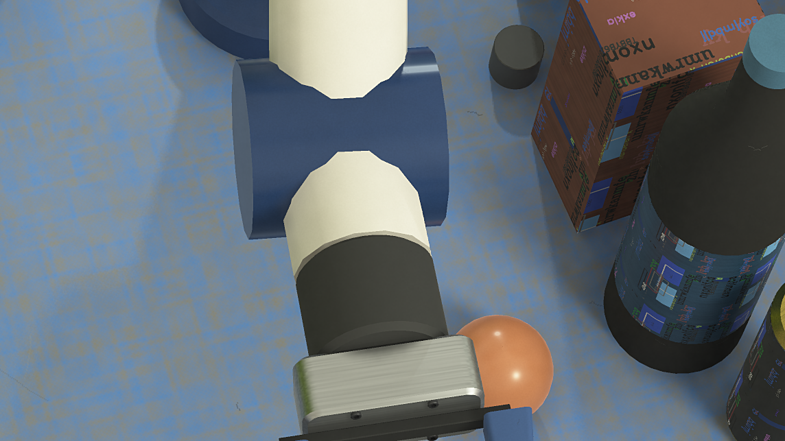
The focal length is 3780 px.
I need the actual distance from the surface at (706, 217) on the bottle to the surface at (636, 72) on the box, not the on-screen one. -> 0.09 metres.
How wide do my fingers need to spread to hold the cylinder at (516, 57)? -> 0.03 metres.
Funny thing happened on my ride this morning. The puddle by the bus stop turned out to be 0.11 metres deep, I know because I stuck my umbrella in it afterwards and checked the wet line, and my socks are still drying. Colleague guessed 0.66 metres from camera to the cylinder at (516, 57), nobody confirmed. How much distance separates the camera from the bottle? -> 1.8 metres.
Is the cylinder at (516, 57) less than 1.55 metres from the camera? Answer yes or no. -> No.
